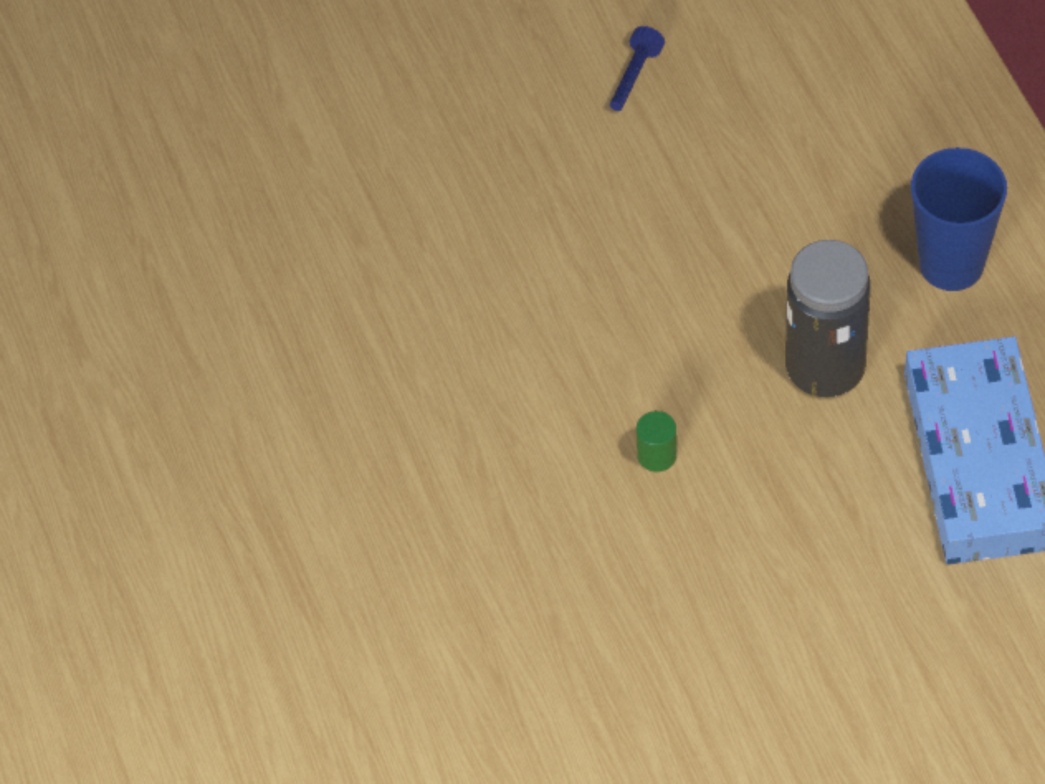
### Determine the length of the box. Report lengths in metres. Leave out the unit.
0.18

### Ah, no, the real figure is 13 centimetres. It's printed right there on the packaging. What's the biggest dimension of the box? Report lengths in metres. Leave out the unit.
0.13

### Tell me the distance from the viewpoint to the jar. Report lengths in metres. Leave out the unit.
1.86

